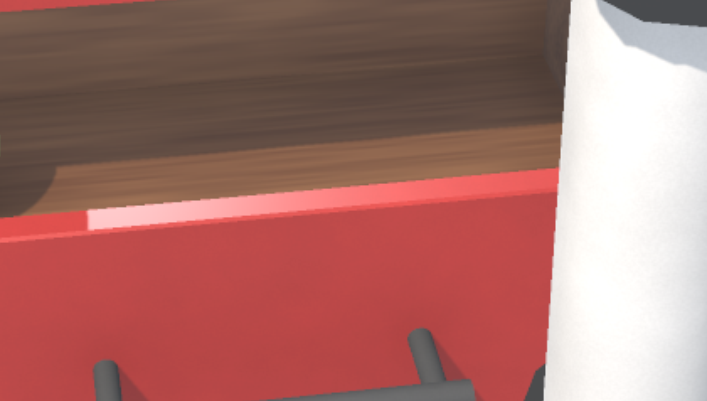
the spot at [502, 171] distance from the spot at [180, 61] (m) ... 0.149
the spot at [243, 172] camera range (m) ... 0.771
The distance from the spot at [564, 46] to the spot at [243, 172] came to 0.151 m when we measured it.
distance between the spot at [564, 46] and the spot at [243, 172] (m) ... 0.151
